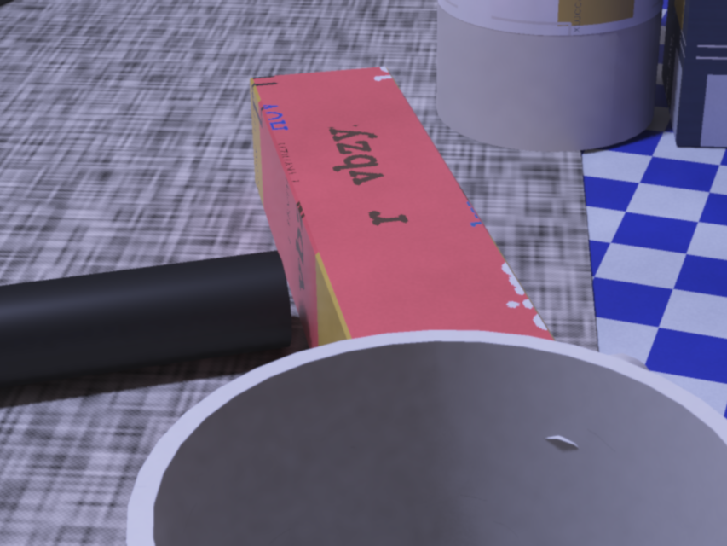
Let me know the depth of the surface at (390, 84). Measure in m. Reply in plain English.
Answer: The surface at (390, 84) sits about 0.439 meters away.
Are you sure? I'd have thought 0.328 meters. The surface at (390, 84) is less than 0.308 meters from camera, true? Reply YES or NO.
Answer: NO
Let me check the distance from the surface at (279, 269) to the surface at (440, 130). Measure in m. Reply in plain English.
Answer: 0.154 meters
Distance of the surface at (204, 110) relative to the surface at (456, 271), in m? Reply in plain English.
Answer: Straight line: 0.208 meters.
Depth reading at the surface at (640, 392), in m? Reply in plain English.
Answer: About 0.194 meters from the camera.
